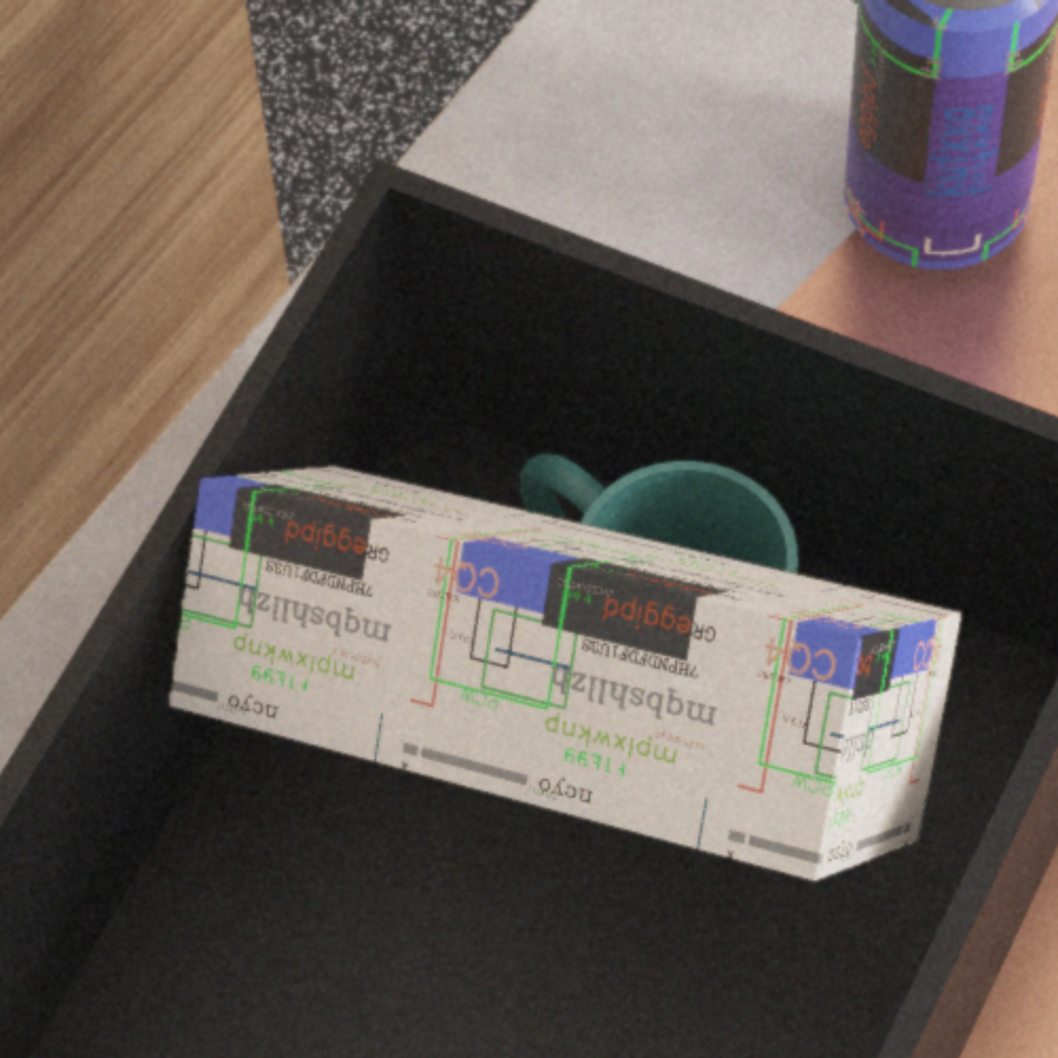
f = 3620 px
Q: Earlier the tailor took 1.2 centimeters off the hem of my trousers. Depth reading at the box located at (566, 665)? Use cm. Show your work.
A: Real size ≈ 21.8 cm
Edge pixels: (187, 582), (932, 757)
Size in the image = √((932 − 187)² + (757 − 582)²) = 765 px
Depth = focal length × real size ÷ size in the image = 3620 × 21.8 ÷ 765 = 103.2 cm
